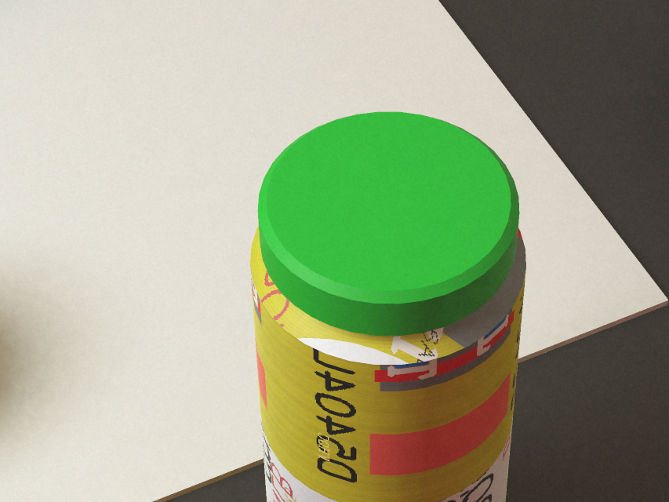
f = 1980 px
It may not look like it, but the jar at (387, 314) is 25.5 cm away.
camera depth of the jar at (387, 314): 25.5 cm
